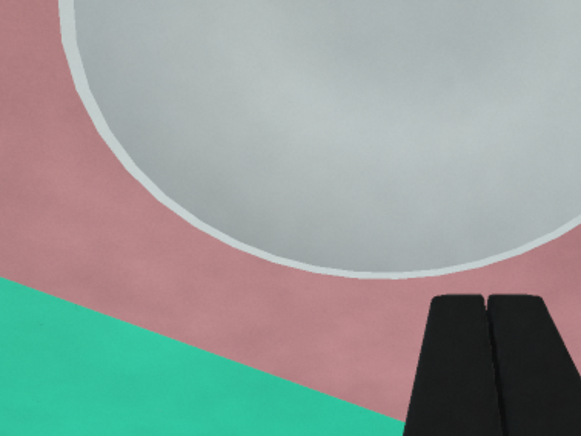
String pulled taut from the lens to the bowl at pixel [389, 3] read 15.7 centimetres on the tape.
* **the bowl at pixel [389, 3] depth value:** 15.7 centimetres
